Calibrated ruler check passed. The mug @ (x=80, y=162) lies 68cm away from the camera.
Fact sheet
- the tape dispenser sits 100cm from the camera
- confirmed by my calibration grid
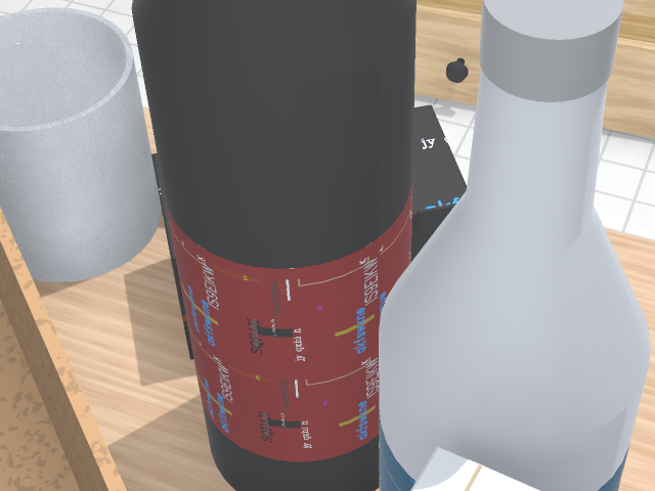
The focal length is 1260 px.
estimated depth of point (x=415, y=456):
42.5cm.
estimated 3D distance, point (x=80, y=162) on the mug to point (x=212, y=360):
17.1cm.
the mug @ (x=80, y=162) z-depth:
68cm.
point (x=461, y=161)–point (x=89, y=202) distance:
119.3cm.
